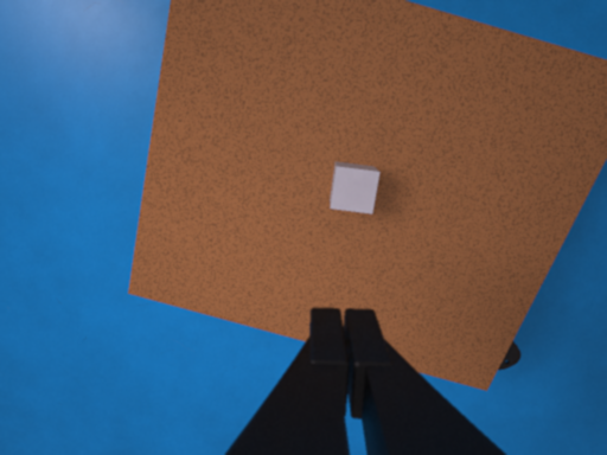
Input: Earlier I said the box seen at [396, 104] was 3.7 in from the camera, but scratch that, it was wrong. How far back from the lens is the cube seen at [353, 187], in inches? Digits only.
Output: 7.2
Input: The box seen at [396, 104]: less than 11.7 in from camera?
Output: yes
